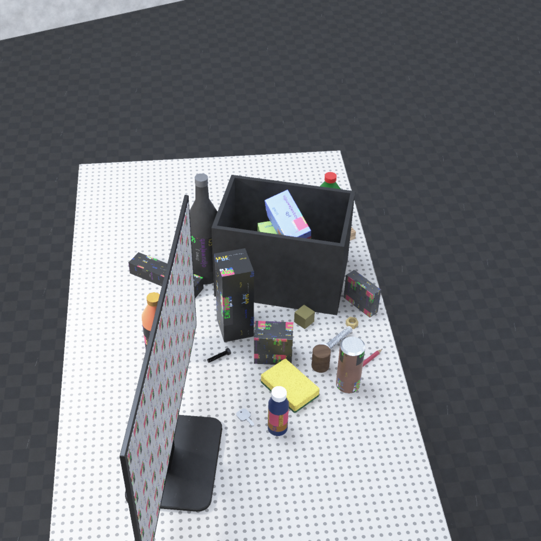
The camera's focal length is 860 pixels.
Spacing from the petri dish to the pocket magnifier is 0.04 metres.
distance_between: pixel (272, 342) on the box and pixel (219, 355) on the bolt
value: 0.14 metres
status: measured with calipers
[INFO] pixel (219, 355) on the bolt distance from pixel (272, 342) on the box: 0.14 metres.
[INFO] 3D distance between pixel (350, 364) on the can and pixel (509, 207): 1.87 metres.
